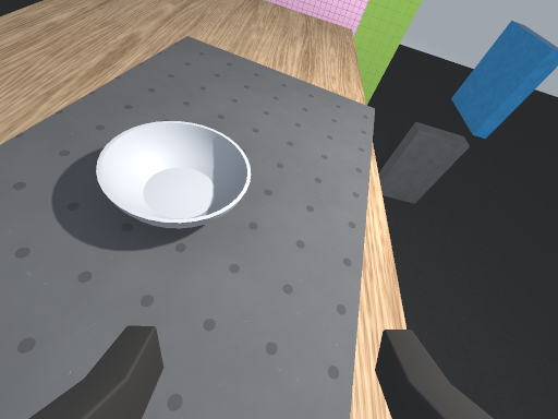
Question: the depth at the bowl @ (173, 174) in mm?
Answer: Approx. 262 mm

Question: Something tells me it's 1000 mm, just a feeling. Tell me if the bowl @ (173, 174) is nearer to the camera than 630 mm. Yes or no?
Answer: Yes

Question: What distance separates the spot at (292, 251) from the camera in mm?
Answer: Approx. 245 mm

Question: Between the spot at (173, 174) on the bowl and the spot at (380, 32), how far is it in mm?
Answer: Approx. 1395 mm

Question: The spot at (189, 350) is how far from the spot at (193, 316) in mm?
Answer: Approx. 21 mm

